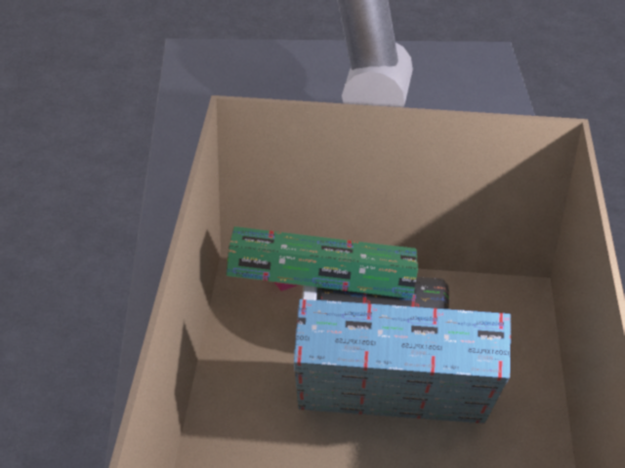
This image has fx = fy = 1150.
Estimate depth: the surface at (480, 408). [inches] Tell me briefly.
43.6 in from the camera.
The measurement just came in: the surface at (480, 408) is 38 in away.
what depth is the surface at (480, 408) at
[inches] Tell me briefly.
The answer is 38 in.
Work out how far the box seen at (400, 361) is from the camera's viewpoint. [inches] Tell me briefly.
The camera is 34.8 in from the box seen at (400, 361).
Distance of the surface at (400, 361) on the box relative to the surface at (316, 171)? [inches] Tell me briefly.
Straight line: 11.2 in.
